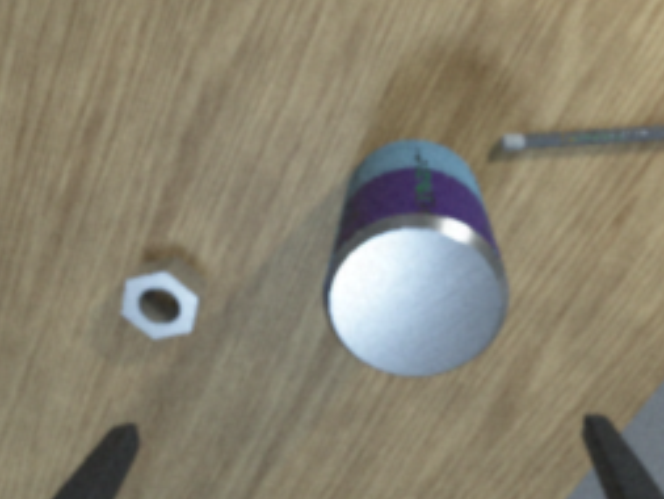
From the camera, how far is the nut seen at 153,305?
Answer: 380 millimetres
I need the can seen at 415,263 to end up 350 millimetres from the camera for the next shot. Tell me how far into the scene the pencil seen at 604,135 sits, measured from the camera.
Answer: 307 millimetres
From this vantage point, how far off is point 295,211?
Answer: 352 millimetres
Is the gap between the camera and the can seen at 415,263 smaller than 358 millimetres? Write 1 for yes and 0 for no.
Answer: 1
